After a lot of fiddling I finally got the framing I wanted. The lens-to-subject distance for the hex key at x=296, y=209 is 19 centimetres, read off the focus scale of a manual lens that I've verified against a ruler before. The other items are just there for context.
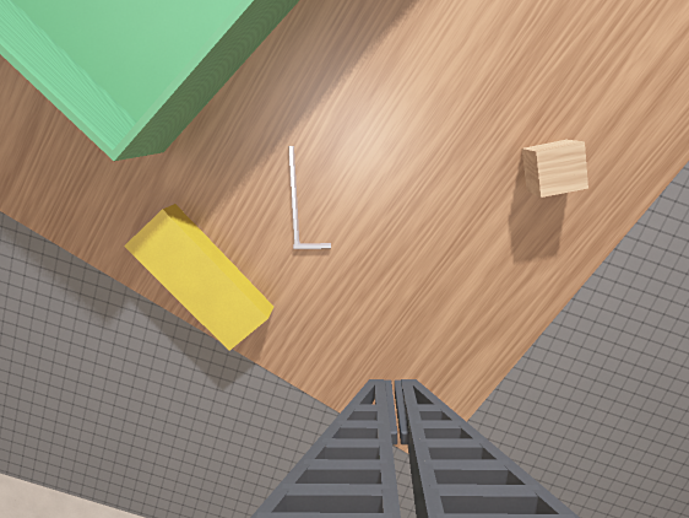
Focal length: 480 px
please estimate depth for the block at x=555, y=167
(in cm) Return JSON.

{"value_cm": 17}

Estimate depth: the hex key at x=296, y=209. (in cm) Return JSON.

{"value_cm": 19}

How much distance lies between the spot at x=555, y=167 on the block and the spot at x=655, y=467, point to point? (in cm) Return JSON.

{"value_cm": 15}

